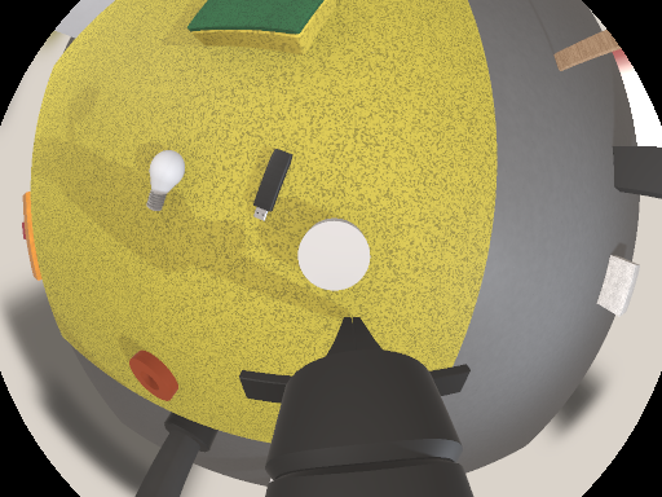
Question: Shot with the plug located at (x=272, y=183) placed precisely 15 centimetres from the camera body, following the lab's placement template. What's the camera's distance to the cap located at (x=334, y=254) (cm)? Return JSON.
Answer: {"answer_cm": 14.9}

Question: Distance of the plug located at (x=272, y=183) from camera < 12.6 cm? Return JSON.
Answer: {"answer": false}

